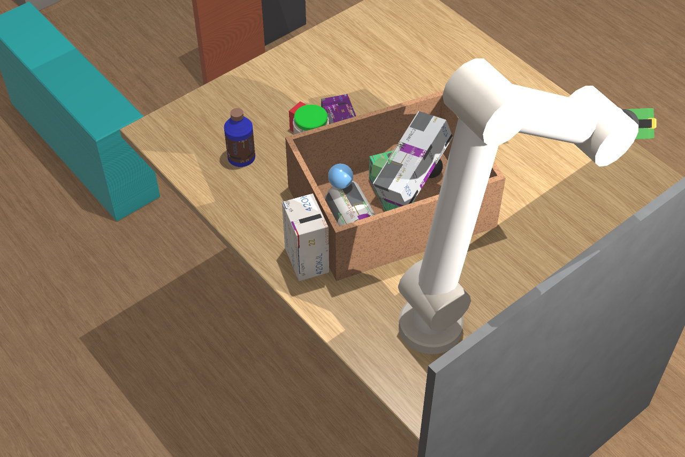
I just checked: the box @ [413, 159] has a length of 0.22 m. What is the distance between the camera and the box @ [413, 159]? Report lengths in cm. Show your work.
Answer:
Actual span = 22.0 cm (as stated)
Endpoints: (387, 201), (439, 117)
Apparent span = sqrt((439 - 387)^2 + (201 - 117)^2) = 99 px
Focal length ≈ 1050 px
Depth = focal length * actual span / apparent span = 1050 * 22.0 / 99 = 233.3 cm
